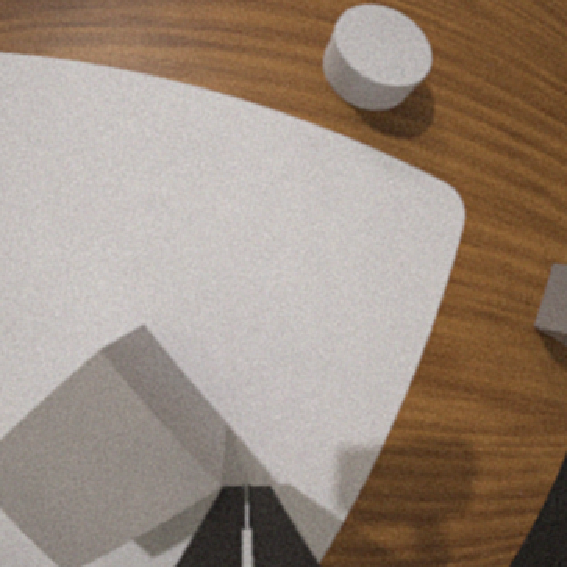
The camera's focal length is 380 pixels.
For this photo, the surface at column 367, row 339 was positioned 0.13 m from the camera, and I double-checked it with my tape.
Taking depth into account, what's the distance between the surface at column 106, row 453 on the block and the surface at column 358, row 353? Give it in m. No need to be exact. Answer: It comes to 0.09 m.
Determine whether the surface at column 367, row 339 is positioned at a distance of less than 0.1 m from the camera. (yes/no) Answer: no
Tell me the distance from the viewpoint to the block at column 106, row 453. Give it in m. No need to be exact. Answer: That's 0.08 m.
